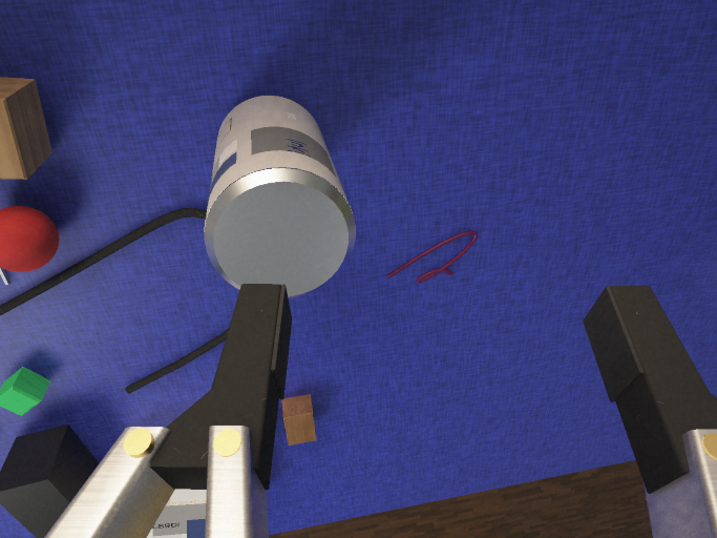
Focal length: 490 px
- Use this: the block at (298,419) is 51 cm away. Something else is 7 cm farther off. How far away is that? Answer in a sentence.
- That would be 58 cm.
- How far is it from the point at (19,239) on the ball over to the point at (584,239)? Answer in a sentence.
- I get 48 cm.
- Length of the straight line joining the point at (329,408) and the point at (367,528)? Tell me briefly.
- 196.9 cm
